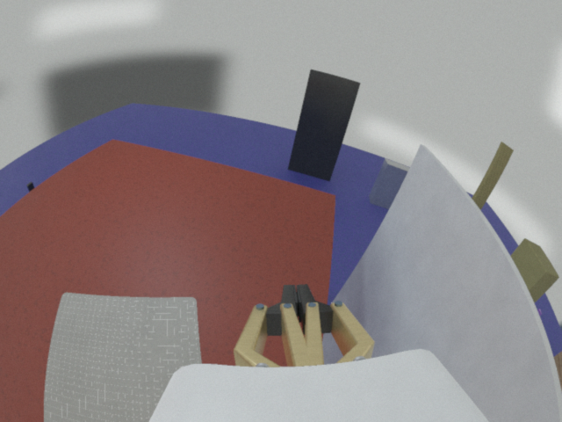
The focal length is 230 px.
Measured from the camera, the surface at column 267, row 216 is 26.2 in away.
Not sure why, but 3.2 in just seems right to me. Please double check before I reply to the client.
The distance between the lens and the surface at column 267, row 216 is 26.2 in.
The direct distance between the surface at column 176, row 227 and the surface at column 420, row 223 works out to 26 in.
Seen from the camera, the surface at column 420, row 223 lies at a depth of 22.1 in.
